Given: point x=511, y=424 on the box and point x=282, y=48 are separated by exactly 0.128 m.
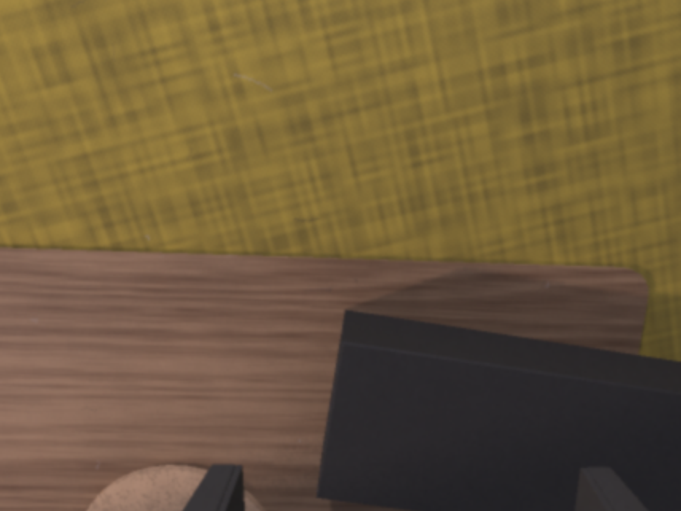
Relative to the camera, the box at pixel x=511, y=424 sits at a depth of 0.158 m.
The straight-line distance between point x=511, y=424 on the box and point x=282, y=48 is 0.128 m.
